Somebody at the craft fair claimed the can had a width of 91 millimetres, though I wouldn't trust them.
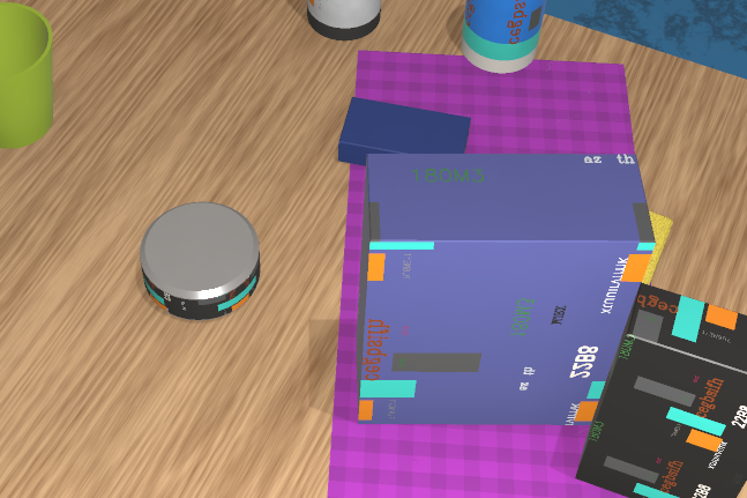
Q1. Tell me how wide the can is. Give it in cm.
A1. Approximately 8.3 centimetres.

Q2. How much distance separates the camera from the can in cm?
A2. 88.5 centimetres, roughly.

